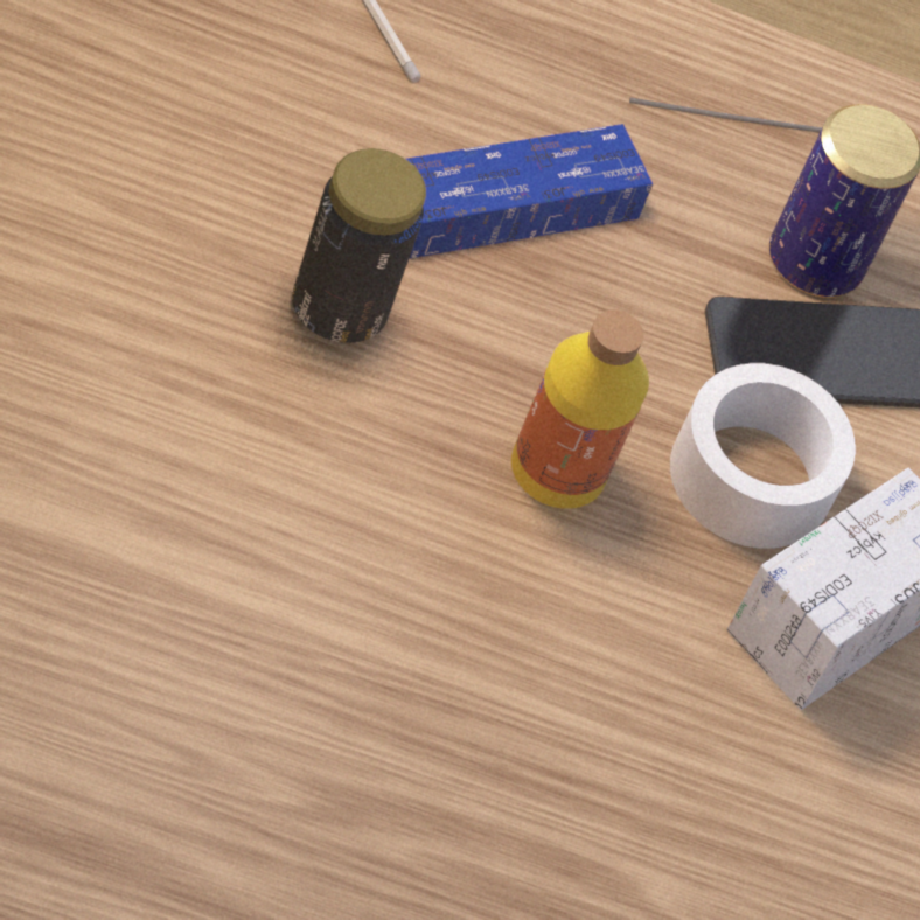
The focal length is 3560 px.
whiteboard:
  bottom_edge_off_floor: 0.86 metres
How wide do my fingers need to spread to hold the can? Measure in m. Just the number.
0.06
